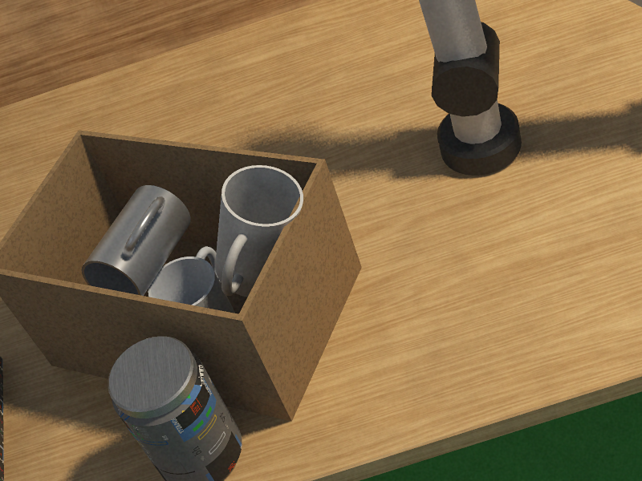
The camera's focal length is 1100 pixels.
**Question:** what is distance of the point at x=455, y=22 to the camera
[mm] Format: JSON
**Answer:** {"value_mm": 1112}

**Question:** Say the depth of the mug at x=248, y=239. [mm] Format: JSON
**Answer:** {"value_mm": 1042}

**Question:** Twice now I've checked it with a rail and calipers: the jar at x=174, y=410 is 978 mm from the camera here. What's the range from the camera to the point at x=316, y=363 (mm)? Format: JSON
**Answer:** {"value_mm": 1133}

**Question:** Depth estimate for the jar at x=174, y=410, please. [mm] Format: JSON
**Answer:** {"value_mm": 978}

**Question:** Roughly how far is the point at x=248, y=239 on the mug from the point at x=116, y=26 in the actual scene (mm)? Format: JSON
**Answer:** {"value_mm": 587}

